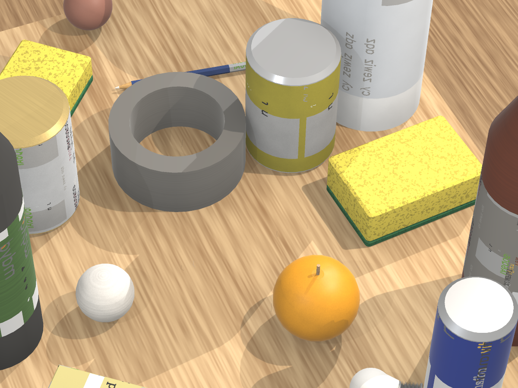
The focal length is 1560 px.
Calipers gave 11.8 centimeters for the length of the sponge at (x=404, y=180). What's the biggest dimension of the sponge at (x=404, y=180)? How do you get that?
Actual span = 11.8 cm (your figure)
Answer: 11.8 cm
